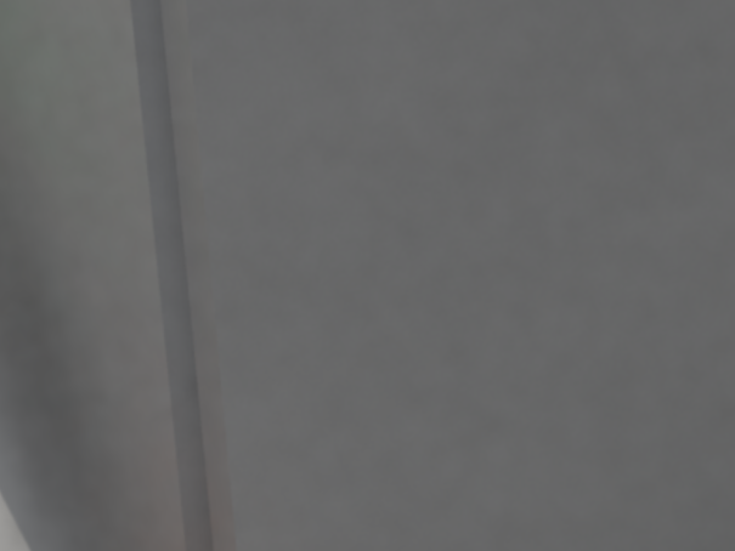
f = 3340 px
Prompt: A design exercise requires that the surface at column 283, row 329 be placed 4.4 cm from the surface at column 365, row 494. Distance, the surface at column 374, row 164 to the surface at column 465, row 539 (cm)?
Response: 7.2

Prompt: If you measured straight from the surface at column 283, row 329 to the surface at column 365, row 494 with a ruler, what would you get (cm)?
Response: 3.5

